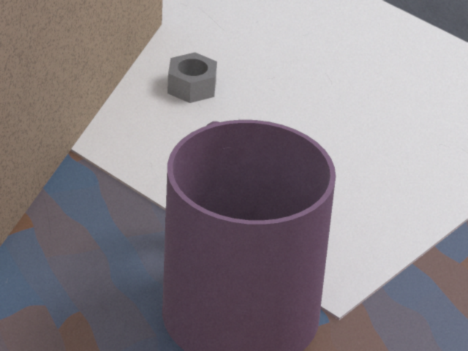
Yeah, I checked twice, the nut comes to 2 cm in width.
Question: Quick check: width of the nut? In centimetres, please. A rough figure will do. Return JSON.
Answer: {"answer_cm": 2}

